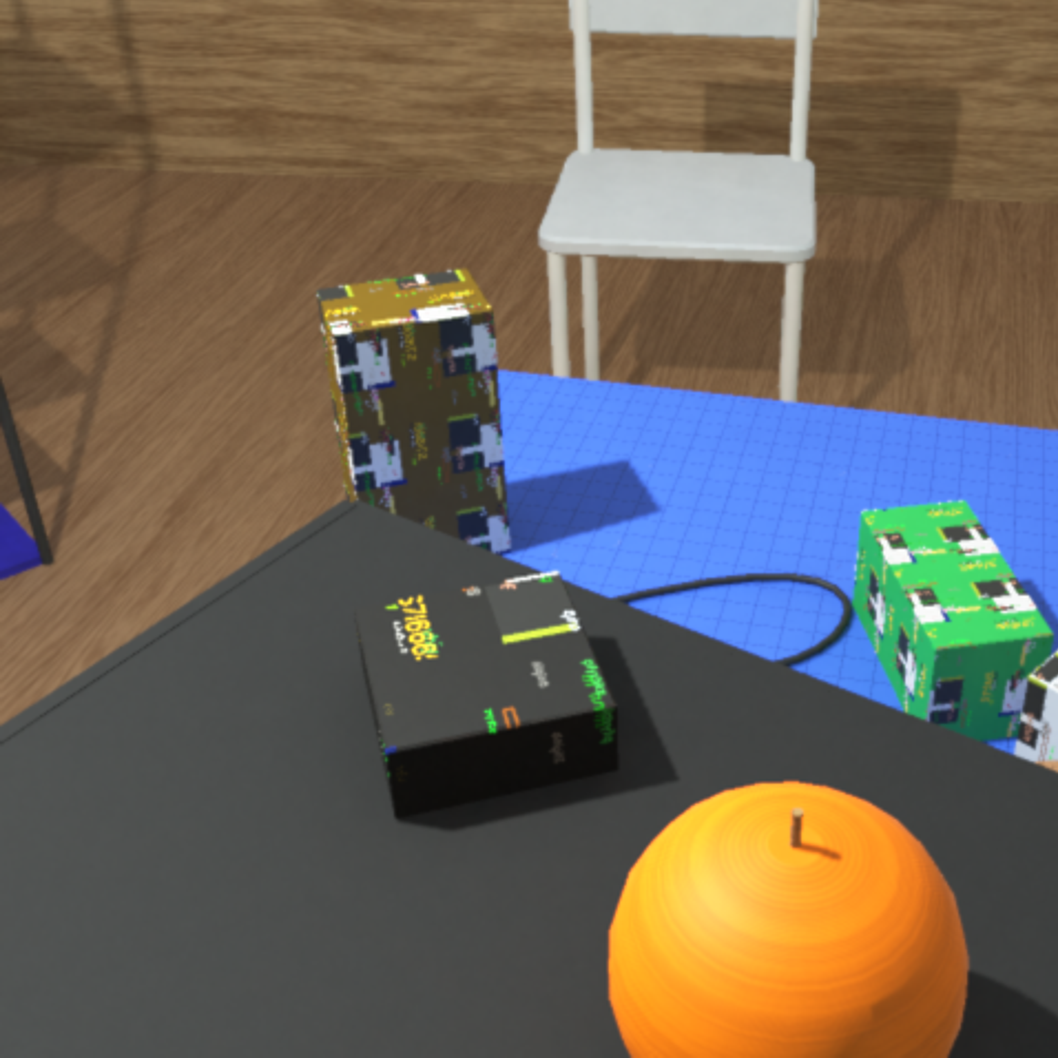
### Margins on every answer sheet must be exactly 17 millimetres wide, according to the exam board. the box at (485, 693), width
70 millimetres

